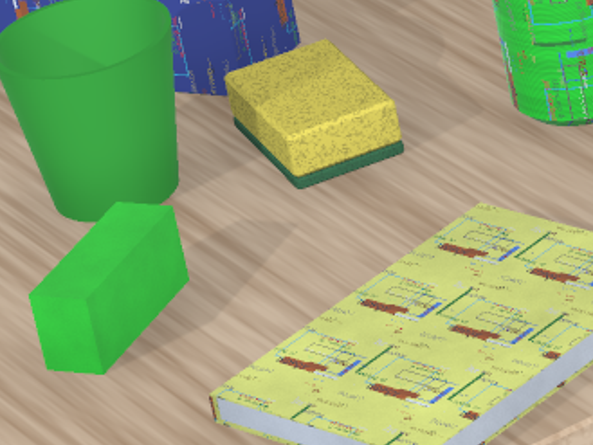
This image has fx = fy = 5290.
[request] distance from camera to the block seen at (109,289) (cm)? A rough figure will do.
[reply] 237
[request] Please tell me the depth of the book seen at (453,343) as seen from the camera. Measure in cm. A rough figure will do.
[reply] 231
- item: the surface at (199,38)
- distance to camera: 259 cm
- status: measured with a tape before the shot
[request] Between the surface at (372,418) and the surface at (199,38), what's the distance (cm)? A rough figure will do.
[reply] 37
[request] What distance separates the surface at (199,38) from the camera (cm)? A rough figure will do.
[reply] 259
